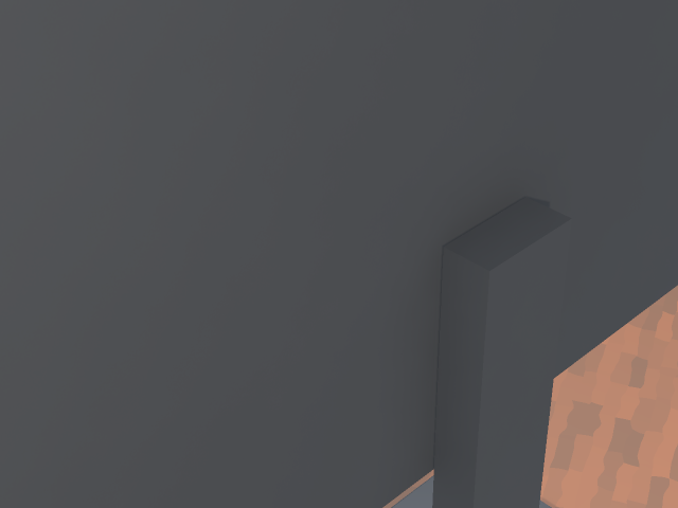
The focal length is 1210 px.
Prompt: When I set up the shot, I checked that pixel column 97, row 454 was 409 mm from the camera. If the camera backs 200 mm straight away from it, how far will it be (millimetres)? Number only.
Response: 609

